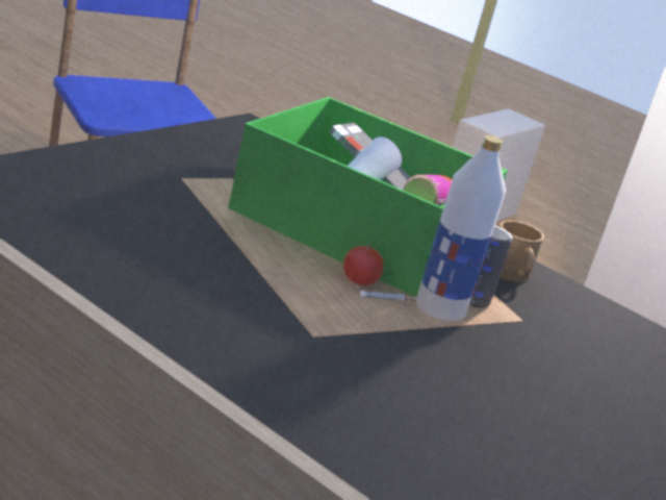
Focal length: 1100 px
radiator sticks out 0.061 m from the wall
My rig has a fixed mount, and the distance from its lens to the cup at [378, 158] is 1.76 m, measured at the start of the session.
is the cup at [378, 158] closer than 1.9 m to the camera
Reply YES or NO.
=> YES.
